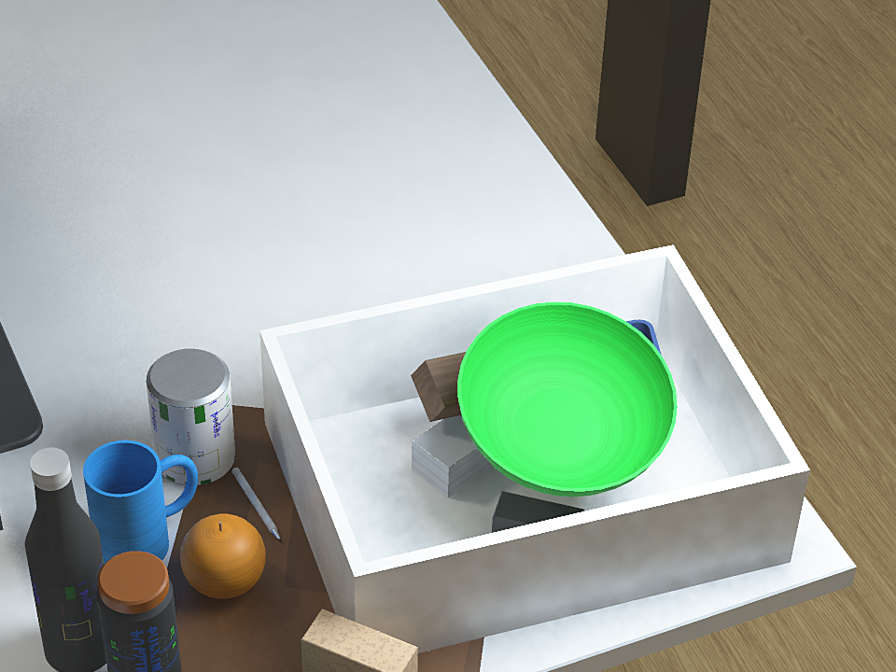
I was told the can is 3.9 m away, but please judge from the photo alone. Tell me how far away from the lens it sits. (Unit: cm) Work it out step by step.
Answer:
Actual span ≈ 10.2 cm
Opposite edges: (186, 349), (194, 463)
Span in the image = √((194 - 186)² + (463 - 349)²) = 114 px
Focal length ≈ 2130 px
Distance = focal length × actual span / span in the image = 2130 × 10.2 / 114 = 190.6 cm
